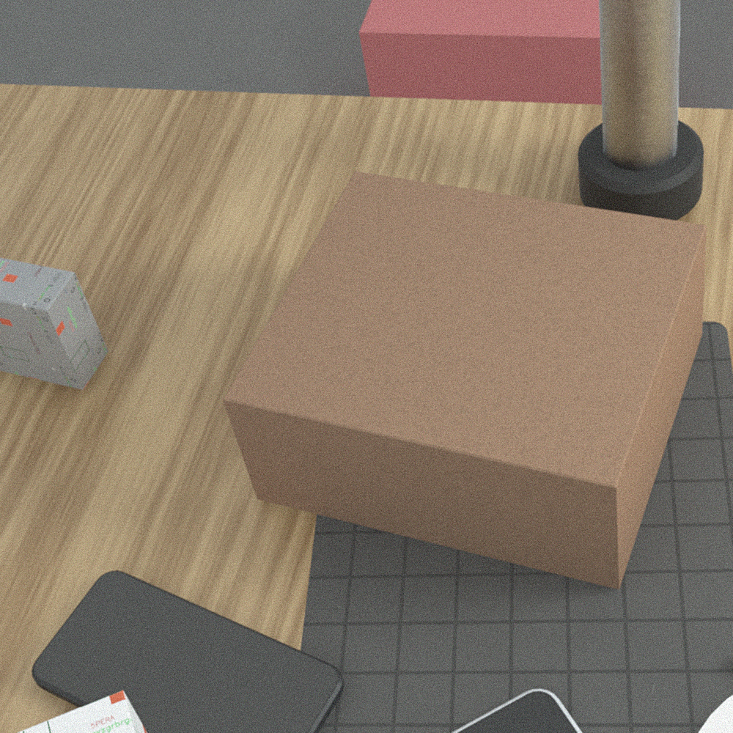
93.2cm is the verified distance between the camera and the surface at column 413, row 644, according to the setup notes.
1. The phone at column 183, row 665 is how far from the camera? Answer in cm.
93.4cm.
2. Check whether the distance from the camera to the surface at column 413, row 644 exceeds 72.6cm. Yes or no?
Yes
